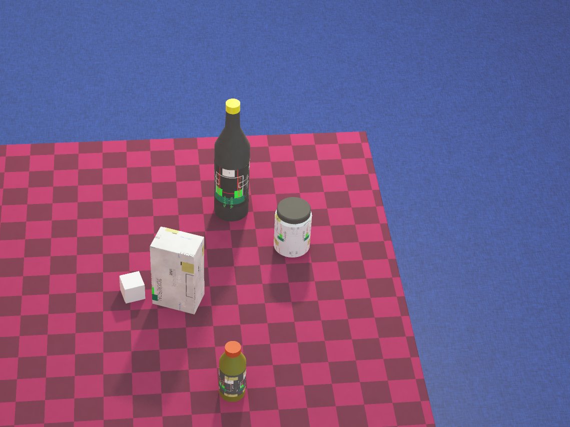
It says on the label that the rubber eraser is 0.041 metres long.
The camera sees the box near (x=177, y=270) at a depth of 2.5 metres.
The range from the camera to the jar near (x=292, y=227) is 2.7 metres.
